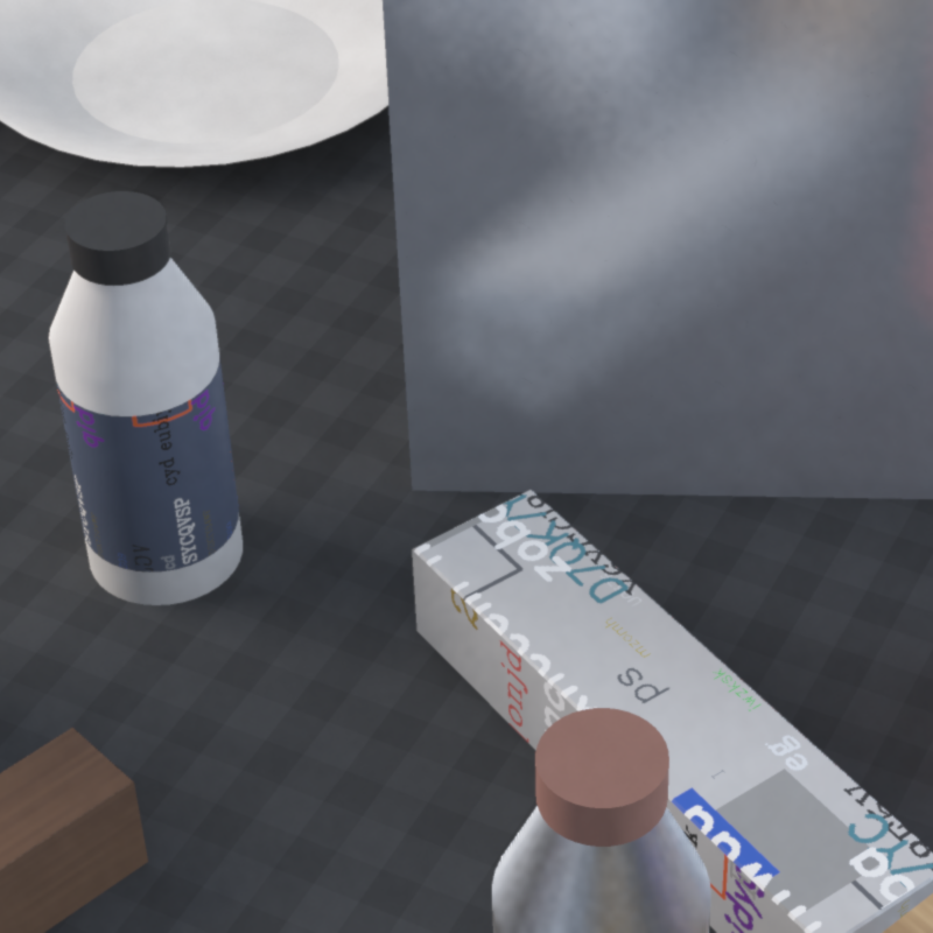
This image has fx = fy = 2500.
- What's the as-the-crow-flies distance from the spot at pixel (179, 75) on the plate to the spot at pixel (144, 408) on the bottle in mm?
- 321 mm.
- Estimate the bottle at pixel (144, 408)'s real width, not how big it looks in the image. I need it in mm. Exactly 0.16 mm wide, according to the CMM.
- 0.16 mm can't be right. It looks like about 50 mm.
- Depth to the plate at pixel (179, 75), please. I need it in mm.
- 1045 mm.
